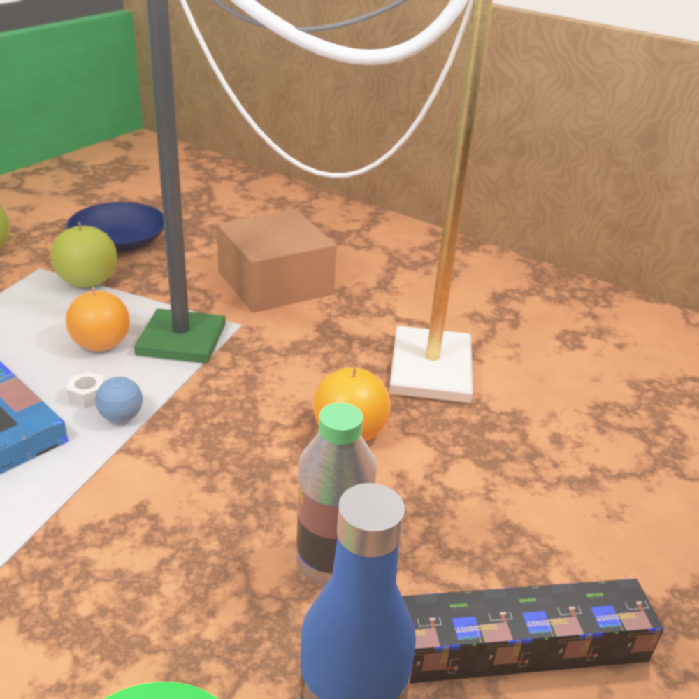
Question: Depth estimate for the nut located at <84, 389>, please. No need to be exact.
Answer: The camera is 76 cm from the nut located at <84, 389>.

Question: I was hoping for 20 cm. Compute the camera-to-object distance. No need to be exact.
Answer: That's 76 cm.

